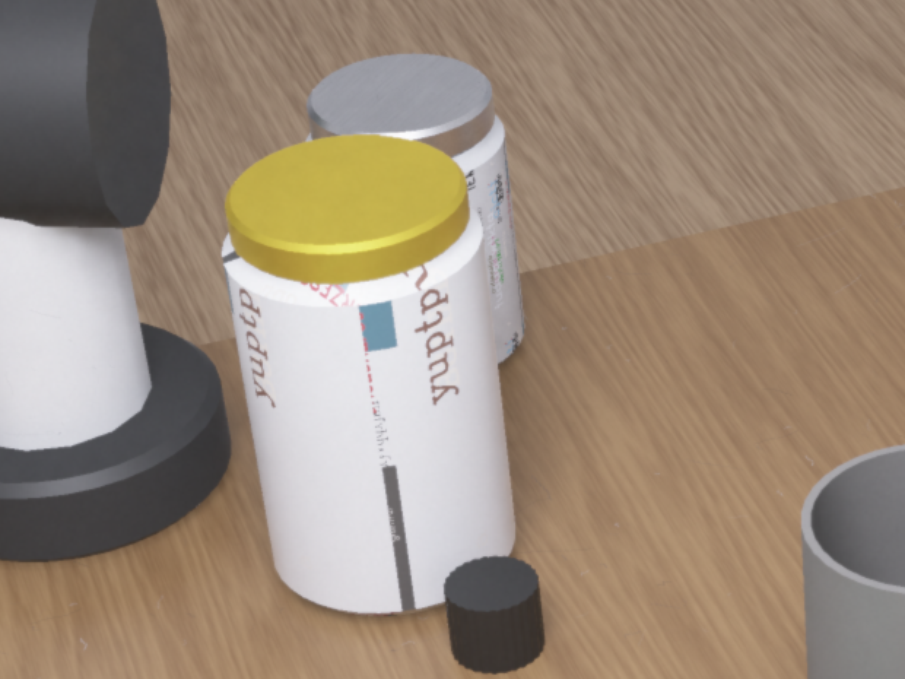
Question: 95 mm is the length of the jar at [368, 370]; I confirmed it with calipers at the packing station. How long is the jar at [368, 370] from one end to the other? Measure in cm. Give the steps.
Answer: True span = 9.5 cm (your figure)
There's nothing to calculate: the length is 9.5 cm.
